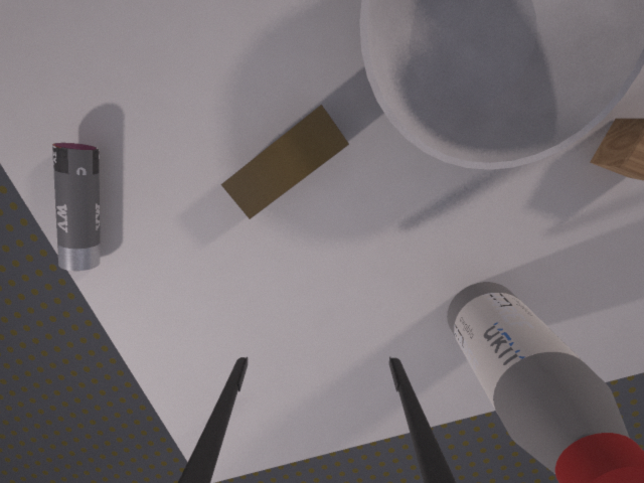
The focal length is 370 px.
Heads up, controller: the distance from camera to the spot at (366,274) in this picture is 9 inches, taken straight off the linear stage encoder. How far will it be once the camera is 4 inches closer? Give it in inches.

5

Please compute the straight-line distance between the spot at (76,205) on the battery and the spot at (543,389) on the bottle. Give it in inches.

9.5

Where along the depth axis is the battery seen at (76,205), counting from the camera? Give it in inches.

7.9

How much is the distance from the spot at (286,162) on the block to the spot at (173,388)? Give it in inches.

7.3

